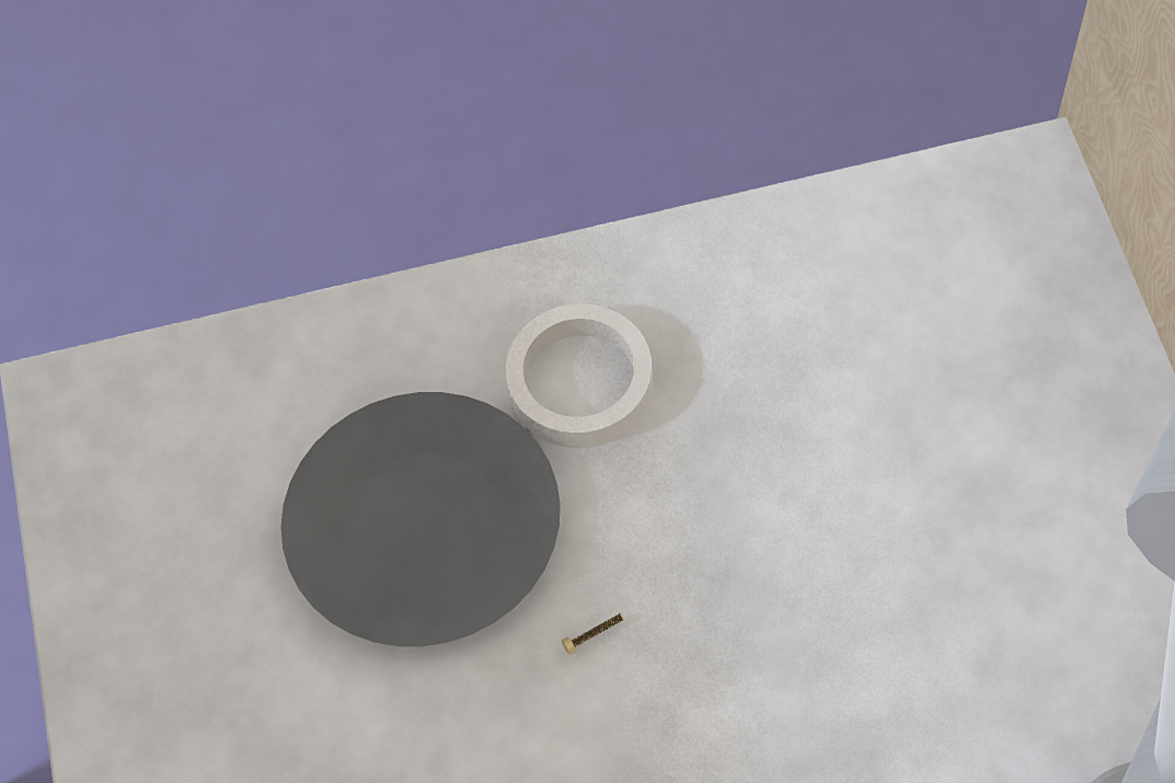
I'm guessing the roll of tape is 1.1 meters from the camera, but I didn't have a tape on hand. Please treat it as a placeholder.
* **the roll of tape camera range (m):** 1.4
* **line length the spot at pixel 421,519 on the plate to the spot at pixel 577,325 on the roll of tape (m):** 0.2
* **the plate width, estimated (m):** 0.2
